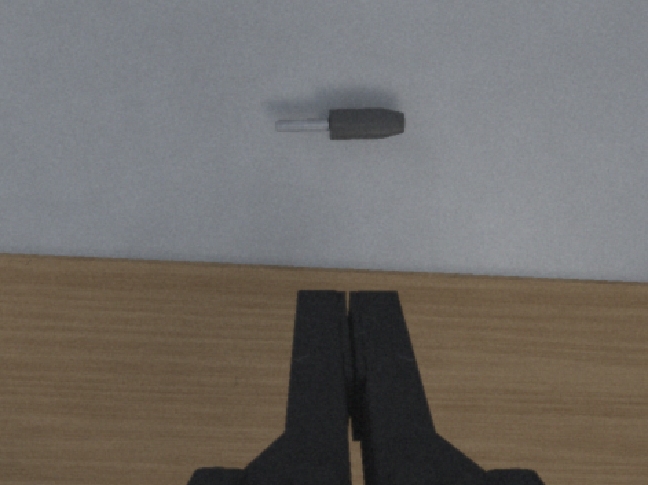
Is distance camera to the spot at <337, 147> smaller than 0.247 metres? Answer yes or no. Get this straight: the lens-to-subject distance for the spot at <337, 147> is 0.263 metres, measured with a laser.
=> No.
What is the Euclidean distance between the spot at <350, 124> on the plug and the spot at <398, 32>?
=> Roughly 0.039 metres.
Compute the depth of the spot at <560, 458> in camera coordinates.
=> Roughly 0.405 metres.
